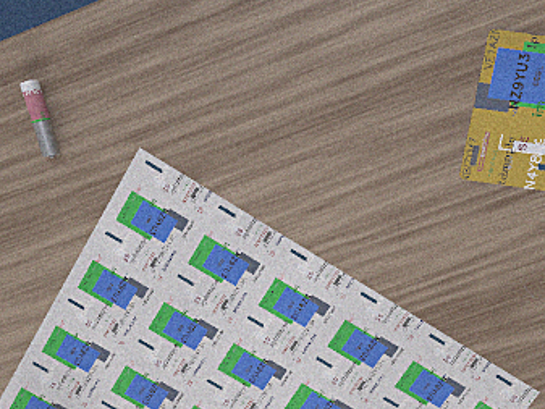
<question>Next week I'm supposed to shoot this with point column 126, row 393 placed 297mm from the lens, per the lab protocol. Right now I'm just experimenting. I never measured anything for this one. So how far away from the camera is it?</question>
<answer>It's about 366mm away.</answer>
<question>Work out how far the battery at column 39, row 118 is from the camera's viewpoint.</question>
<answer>The depth is 330mm.</answer>
